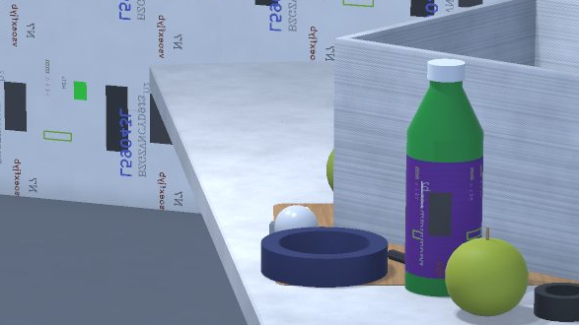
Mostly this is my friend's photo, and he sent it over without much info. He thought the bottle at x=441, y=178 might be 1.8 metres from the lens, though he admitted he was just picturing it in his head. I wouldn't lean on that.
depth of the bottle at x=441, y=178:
2.41 metres.
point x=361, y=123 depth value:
2.59 metres.
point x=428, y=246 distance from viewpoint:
2.42 metres.
